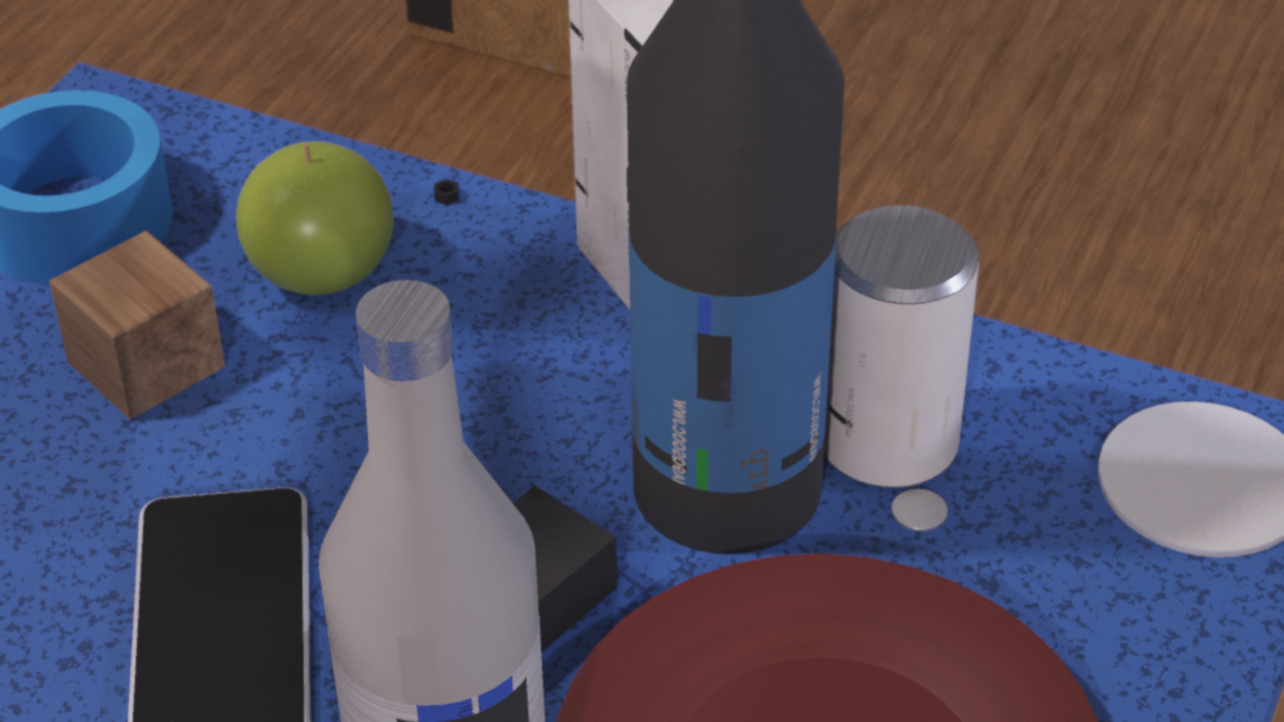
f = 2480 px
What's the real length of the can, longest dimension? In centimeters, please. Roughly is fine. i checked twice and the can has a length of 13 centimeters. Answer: 13 centimeters
